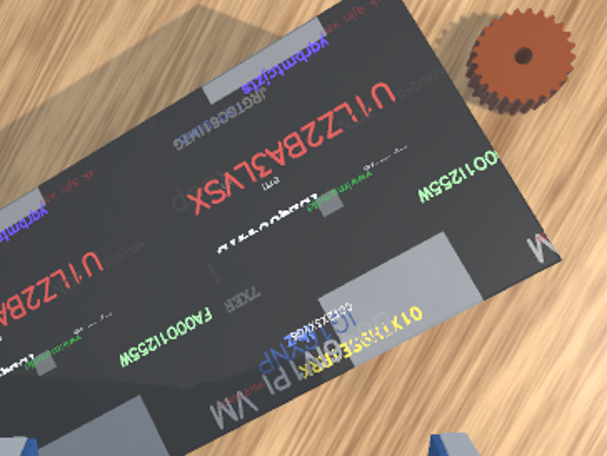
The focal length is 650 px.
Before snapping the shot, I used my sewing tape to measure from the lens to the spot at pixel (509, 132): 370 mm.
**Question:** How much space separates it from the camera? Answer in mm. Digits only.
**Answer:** 370

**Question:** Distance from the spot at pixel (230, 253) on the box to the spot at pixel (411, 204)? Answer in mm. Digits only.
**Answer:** 70

